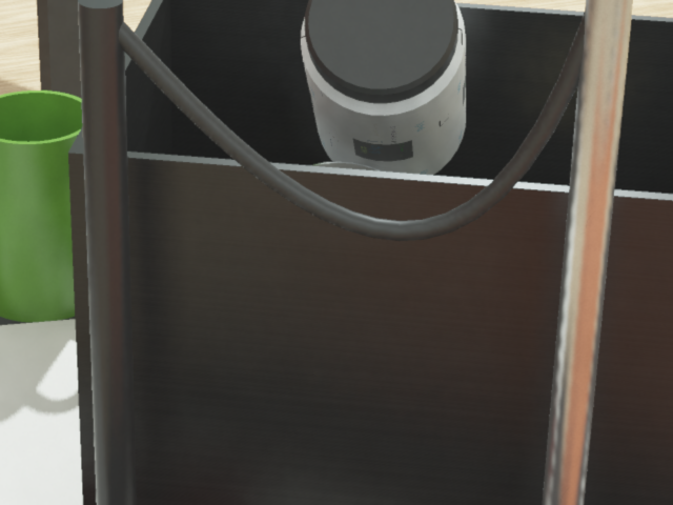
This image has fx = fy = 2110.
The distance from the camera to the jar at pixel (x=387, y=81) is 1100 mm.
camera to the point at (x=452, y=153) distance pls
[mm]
1235
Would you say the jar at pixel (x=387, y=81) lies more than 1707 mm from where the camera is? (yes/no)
no
